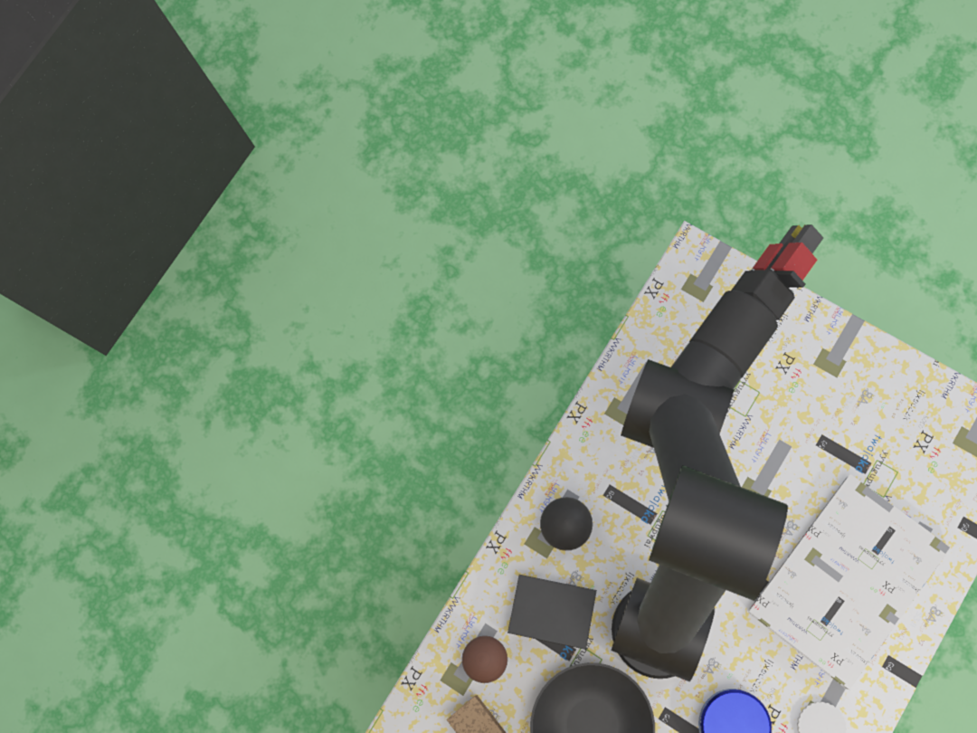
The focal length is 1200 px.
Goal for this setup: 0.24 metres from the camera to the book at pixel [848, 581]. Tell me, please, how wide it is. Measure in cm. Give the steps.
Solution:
Distance from the camera ≈ 147.0 cm
Opposite edges: (798, 544), (899, 619)
Span in pixels = √((899 - 798)² + (619 - 544)²) = 126 px
Physical span = distance from the camera · span in pixels / focal length = 147.0 · 126 / 1200 = 15.4 cm
